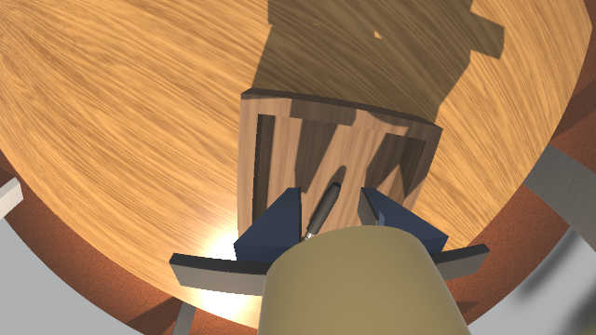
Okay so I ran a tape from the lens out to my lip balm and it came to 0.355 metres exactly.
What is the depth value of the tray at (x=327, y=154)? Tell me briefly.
It's about 0.119 metres away.
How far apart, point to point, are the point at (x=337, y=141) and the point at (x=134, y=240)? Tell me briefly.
Just about 0.185 metres.
